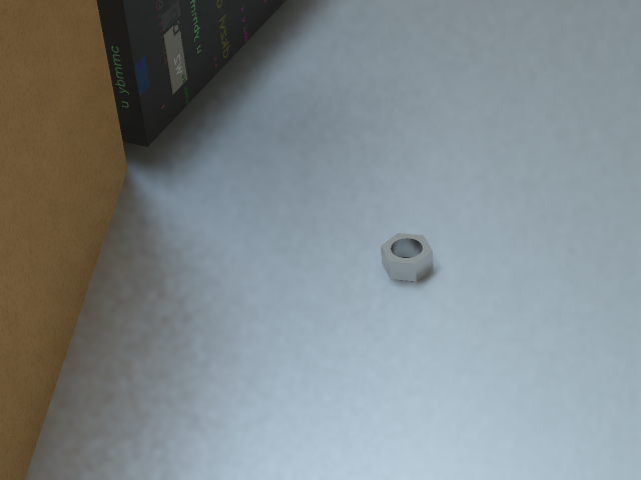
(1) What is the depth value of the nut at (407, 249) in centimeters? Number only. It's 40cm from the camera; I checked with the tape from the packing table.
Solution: 40
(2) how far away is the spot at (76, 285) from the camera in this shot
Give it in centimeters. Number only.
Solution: 38.8
